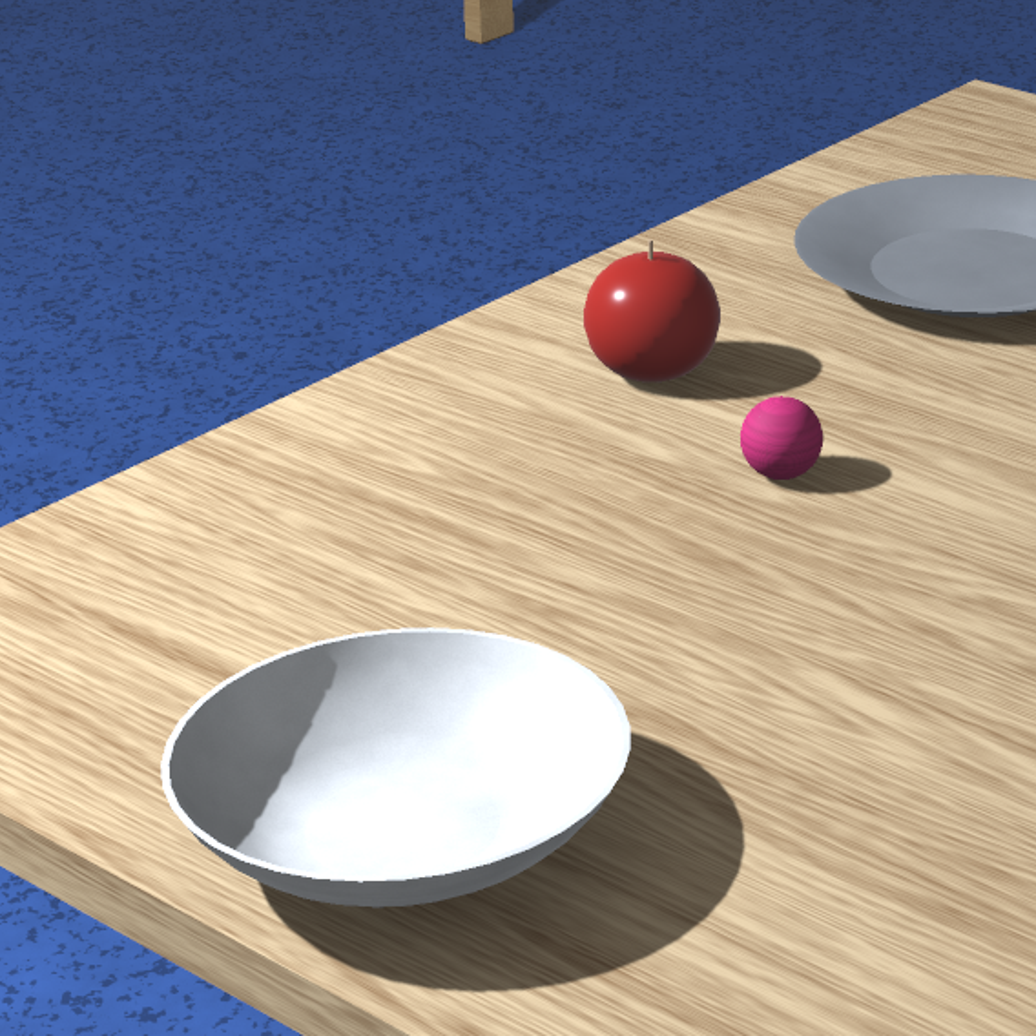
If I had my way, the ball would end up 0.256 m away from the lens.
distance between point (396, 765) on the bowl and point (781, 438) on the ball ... 0.286 m.
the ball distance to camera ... 1.41 m.
